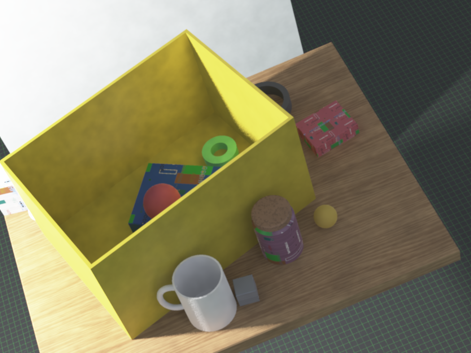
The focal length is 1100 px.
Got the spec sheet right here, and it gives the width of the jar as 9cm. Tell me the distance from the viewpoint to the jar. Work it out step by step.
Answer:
Physical size ≈ 9.0 cm (as stated)
Edge pixels: (256, 236), (297, 223)
Apparent size = √((297 - 256)² + (236 - 223)²) = 43 px
Distance from the camera = focal length × physical size / apparent size = 1100 × 9.0 / 43 = 230.2 cm
